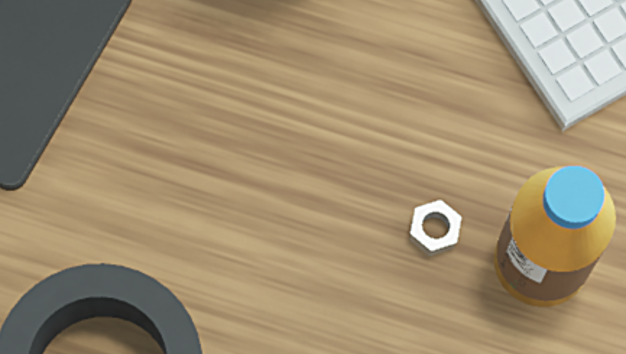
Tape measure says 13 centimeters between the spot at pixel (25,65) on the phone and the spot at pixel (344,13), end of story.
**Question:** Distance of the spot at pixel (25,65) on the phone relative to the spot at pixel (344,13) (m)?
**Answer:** 0.13 m

